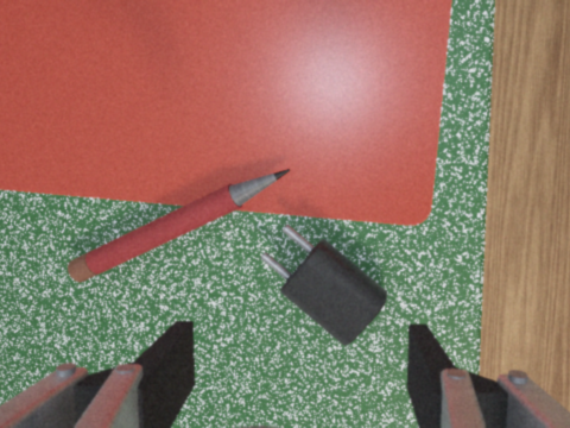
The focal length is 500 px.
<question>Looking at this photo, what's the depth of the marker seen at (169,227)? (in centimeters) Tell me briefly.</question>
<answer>Depth: 26.8 cm.</answer>
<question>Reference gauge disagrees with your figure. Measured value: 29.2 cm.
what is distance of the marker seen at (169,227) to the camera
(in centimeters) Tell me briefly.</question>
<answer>Depth: 29.2 cm.</answer>
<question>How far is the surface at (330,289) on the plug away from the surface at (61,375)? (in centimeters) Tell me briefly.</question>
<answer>It comes to 14.9 cm.</answer>
